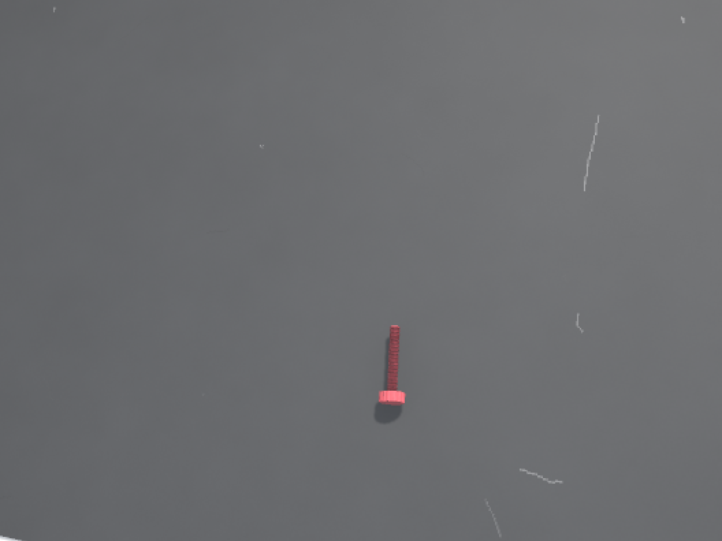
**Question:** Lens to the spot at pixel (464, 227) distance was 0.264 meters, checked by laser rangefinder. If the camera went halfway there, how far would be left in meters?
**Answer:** It works out to 0.132 meters.

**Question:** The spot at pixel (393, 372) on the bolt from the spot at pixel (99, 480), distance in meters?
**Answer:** I get 0.122 meters.

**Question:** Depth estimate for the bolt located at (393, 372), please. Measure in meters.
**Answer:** 0.241 meters from the camera.

